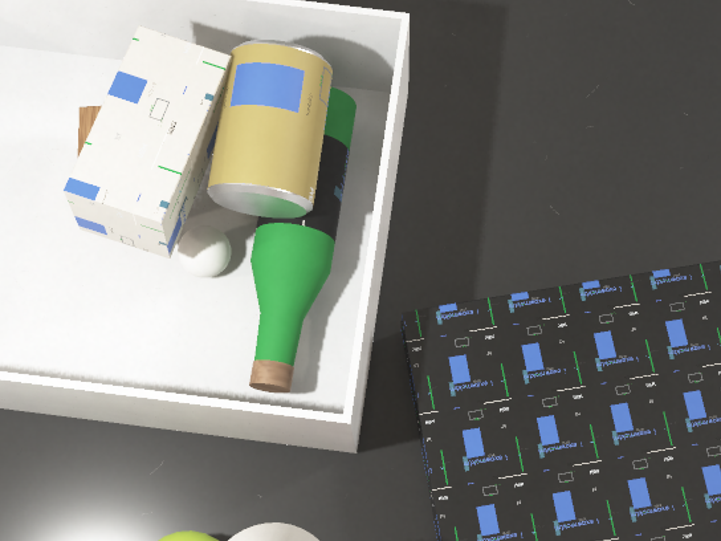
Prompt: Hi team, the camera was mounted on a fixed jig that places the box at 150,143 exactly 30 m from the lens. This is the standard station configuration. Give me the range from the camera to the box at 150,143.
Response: It looks closer to 29.7 inches, so I'd double-check that 30 m.

